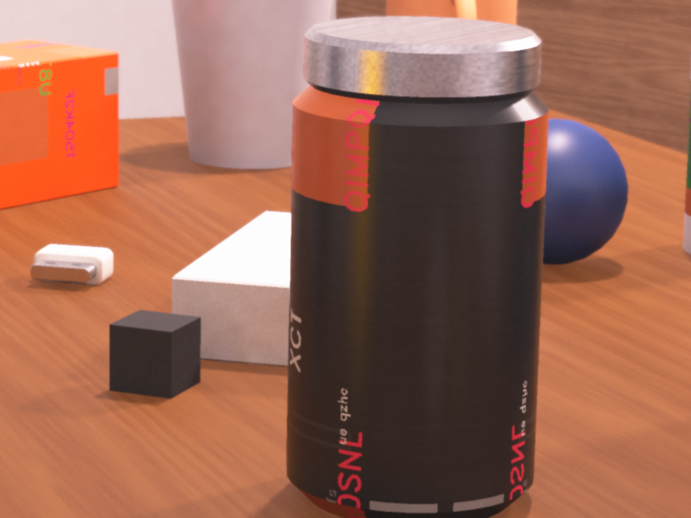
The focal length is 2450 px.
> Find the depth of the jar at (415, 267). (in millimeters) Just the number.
622
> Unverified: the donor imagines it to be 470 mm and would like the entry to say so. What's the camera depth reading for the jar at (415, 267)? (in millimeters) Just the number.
622
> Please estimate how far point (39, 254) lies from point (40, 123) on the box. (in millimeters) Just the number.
151
